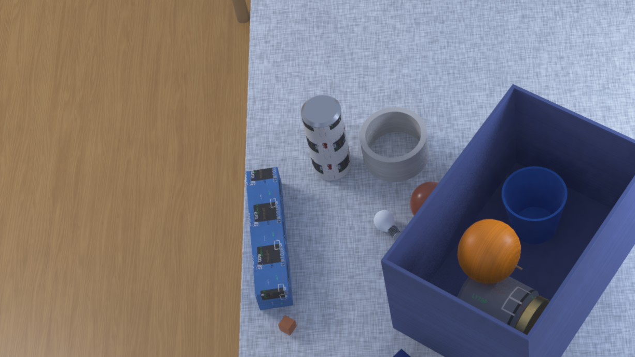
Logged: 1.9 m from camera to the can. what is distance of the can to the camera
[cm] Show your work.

Depth = 190.0 cm (as stated)
Answer: 190.0 cm
